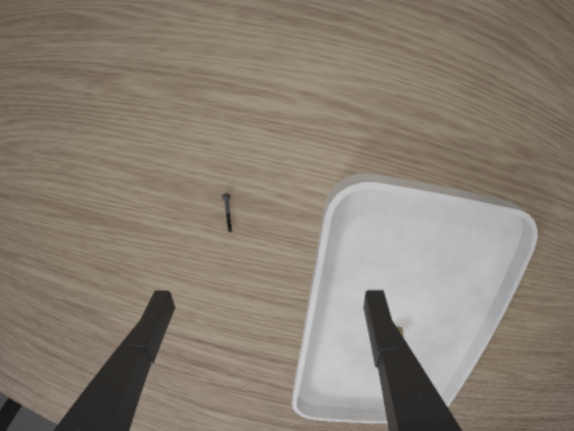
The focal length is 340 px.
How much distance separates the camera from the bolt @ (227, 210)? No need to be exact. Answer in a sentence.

The distance from the camera to the bolt @ (227, 210) is 8 inches.

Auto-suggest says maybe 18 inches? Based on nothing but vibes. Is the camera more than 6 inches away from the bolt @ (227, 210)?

yes

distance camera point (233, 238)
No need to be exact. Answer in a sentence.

Point (233, 238) is at a depth of 9 inches.

